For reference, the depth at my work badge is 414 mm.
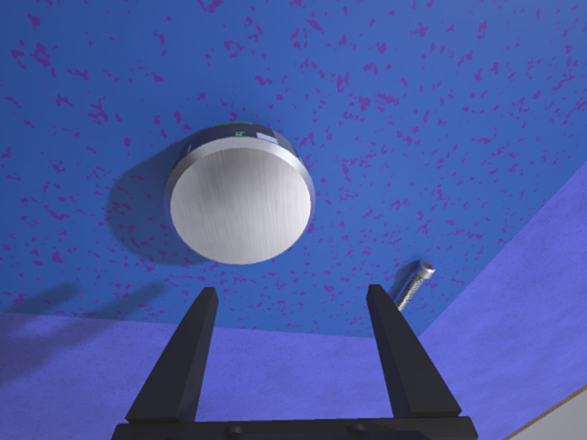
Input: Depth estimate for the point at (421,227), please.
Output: 242 mm.
